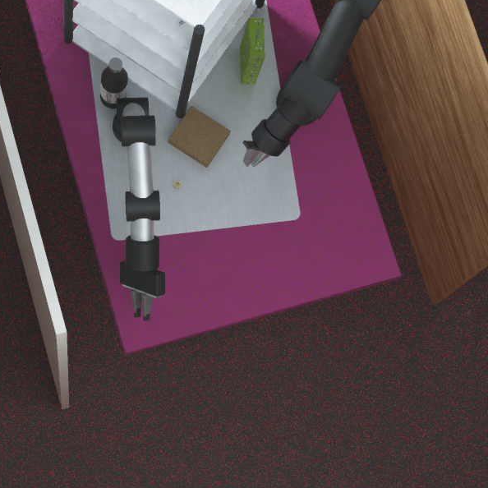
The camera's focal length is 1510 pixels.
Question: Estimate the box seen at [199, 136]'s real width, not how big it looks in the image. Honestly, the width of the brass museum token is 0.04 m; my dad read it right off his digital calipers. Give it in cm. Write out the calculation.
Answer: Distance: about 346.1 cm
Edge pixels: (179, 123), (218, 149)
Size in the image = sqrt((218 - 179)^2 + (149 - 123)^2) = 47 px
Physical size = distance * size in the image / focal length = 346.1 * 47 / 1510 = 10.8 cm
